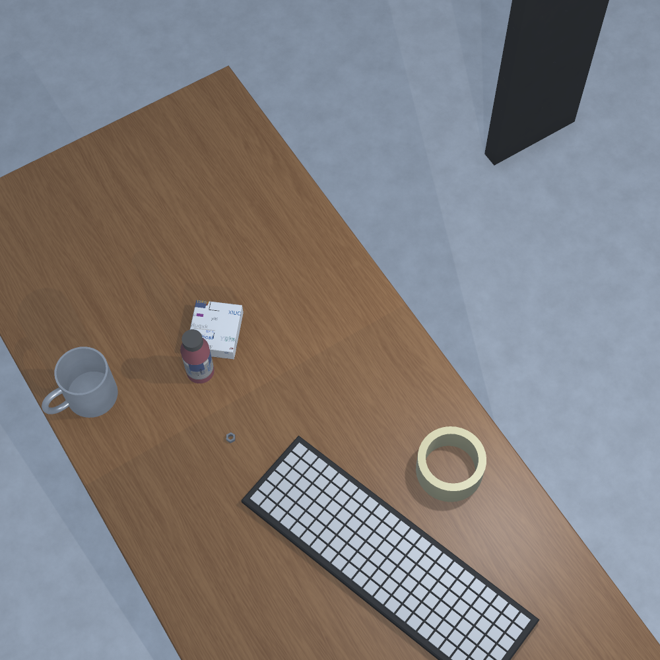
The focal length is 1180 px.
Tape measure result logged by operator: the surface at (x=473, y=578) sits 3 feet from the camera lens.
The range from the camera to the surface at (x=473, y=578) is 3 feet.
